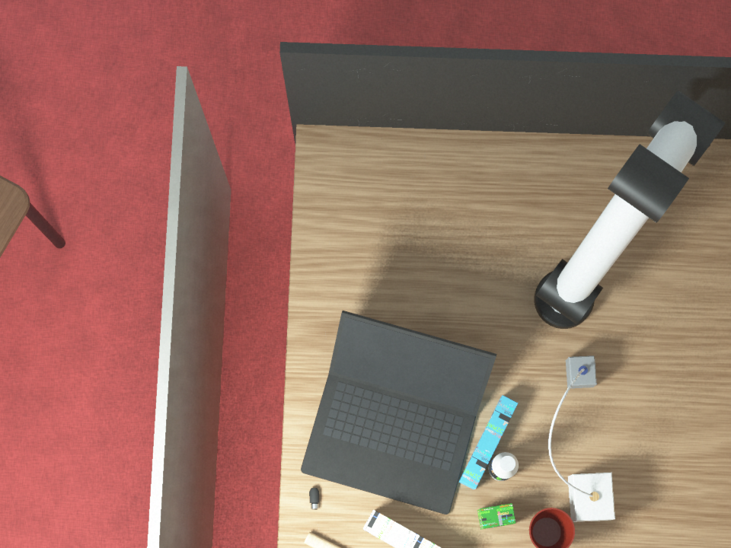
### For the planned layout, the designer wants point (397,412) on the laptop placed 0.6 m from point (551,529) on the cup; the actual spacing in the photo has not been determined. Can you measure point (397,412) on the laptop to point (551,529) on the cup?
0.4 m

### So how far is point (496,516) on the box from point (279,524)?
0.4 m

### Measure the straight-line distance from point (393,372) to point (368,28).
1.2 m

